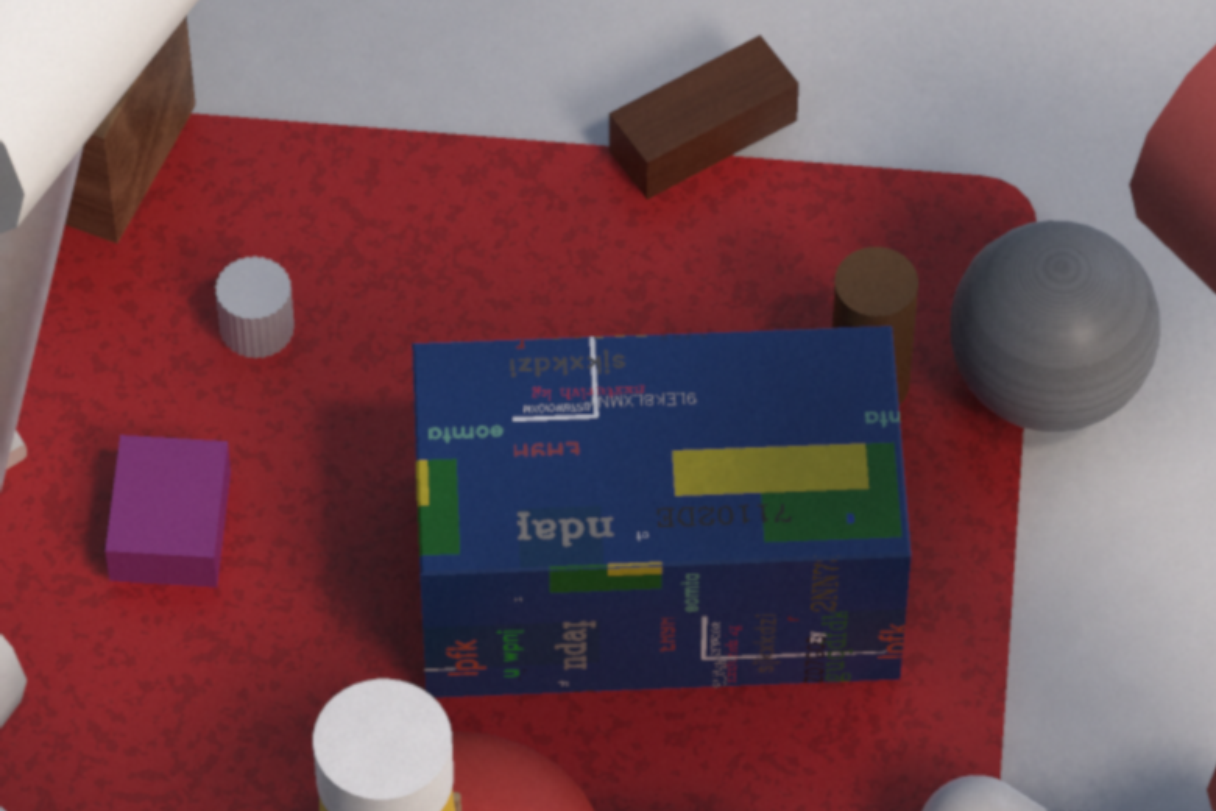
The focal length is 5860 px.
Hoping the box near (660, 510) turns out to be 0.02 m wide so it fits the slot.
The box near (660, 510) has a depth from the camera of 1.5 m.
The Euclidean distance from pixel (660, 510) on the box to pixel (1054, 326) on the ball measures 0.12 m.
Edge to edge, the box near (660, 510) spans 0.13 m.
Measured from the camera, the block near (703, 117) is 1.62 m away.
